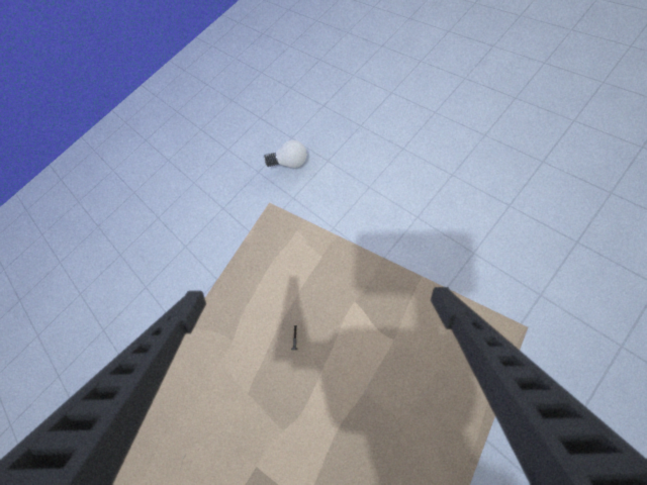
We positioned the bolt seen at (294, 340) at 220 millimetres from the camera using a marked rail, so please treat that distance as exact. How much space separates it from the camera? 220 millimetres
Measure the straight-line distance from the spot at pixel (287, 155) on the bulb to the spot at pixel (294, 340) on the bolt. 175 millimetres
